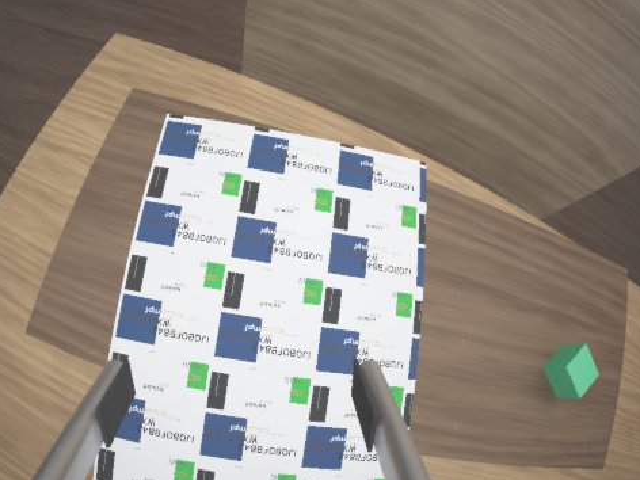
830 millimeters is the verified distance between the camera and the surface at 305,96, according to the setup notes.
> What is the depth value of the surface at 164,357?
approx. 240 millimeters
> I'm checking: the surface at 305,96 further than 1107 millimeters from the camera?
no
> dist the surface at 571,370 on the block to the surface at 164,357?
approx. 304 millimeters
